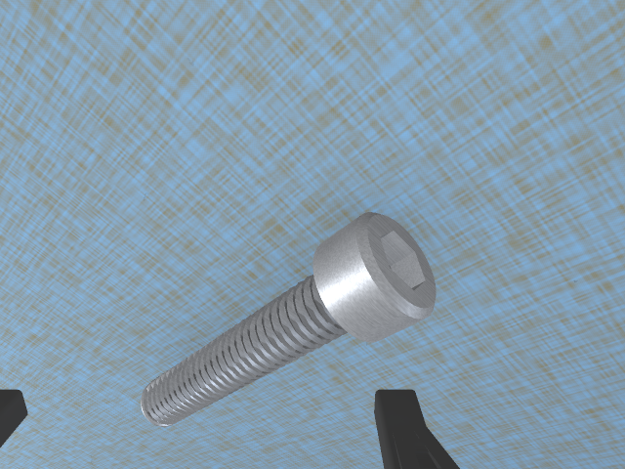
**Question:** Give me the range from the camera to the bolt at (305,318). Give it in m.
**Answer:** 0.123 m

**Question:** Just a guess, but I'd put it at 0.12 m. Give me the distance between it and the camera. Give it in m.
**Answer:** 0.123 m

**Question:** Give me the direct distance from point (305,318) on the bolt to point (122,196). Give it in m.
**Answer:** 0.07 m

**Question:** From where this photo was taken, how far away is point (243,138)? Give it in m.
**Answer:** 0.119 m

